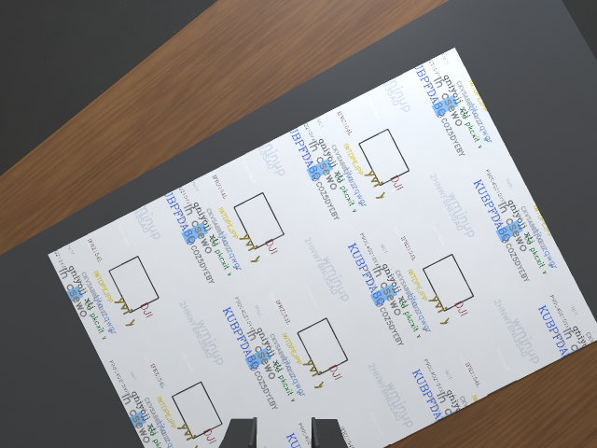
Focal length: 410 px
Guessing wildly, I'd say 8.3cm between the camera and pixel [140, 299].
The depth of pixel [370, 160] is 26.7cm.
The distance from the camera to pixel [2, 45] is 110.5cm.
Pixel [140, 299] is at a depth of 26.7cm.
